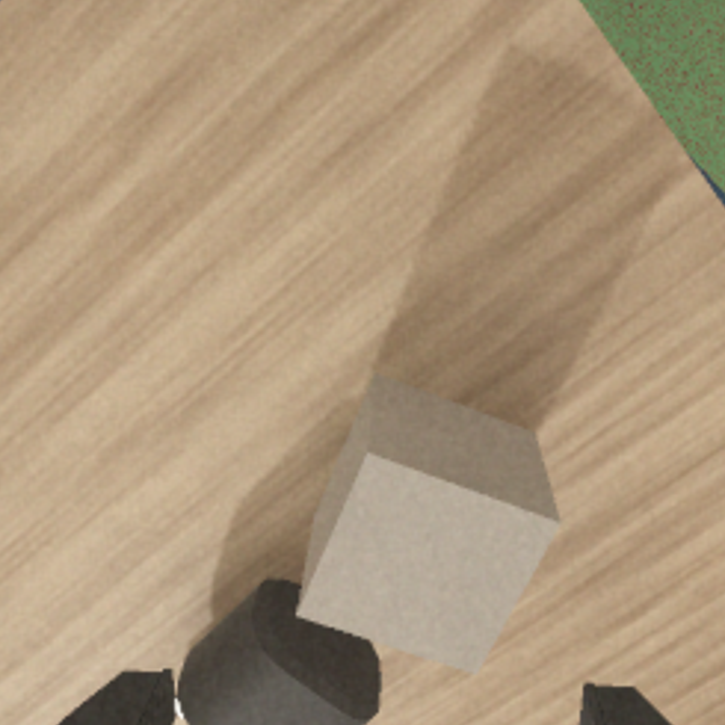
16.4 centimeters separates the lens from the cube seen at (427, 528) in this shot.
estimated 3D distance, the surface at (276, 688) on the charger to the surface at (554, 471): 7.5 centimeters
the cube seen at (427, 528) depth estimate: 16.4 centimeters
